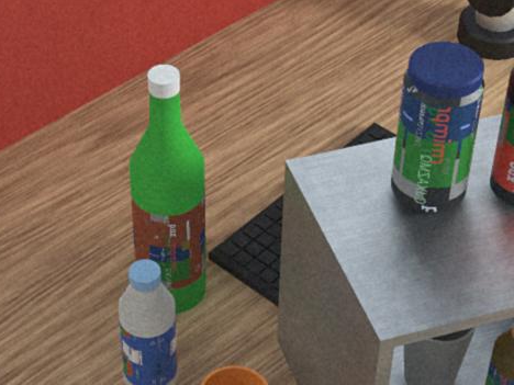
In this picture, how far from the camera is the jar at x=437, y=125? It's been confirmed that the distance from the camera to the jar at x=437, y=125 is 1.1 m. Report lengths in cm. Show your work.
Distance = 110.0 cm (as stated)
There's nothing to calculate: the depth is 110.0 cm.
